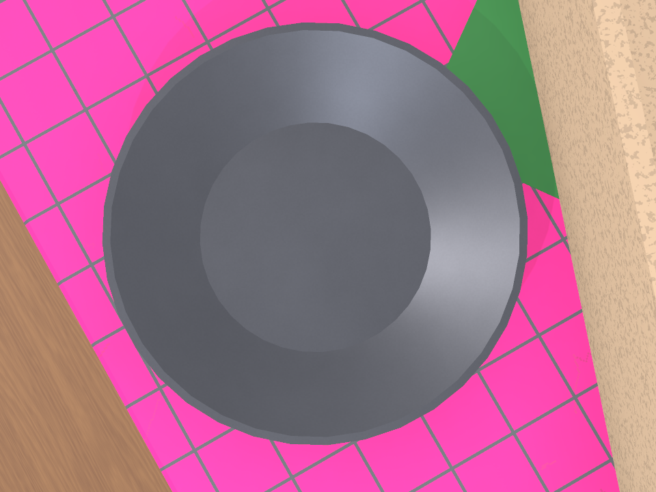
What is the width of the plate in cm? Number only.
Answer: 15.8
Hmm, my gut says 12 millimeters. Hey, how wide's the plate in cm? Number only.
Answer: 15.8
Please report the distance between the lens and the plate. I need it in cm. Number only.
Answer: 55.4
